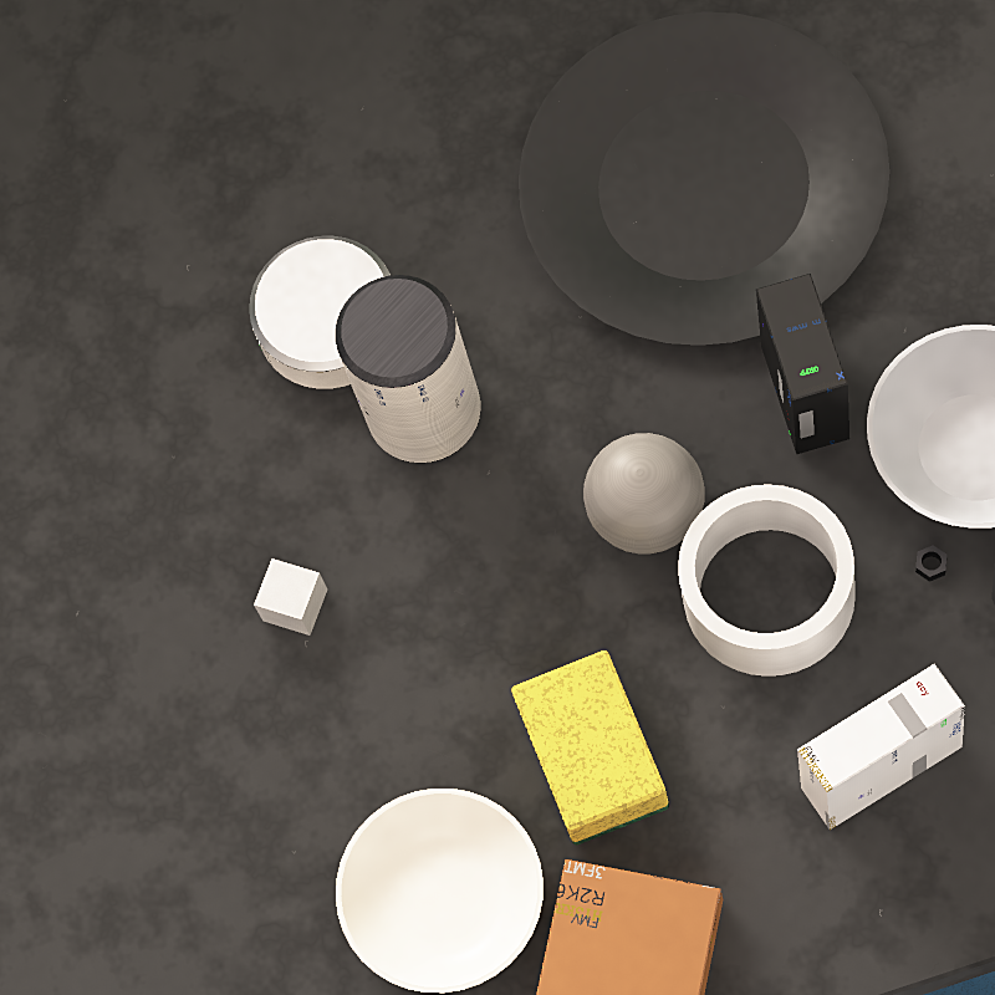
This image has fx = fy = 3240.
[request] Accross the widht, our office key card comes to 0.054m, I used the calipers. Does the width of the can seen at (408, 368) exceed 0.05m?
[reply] Yes
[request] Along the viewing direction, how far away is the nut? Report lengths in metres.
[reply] 1.77m
